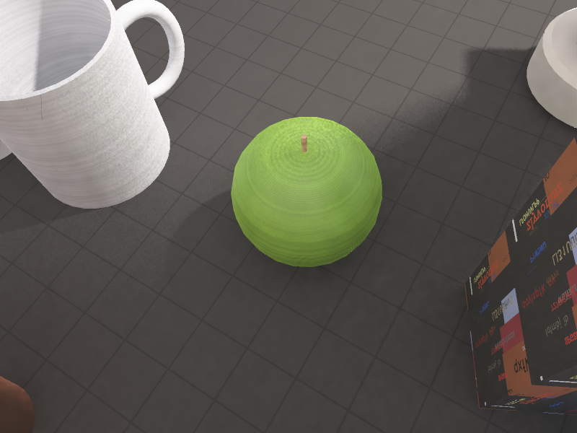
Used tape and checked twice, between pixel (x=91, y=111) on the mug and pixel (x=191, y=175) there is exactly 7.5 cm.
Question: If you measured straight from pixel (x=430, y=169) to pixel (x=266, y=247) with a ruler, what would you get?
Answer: 11.6 cm

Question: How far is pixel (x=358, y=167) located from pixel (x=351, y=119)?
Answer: 9.9 cm

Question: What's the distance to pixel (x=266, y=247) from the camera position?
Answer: 21.1 cm

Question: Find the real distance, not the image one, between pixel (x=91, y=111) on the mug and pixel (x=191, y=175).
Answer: 7.5 cm

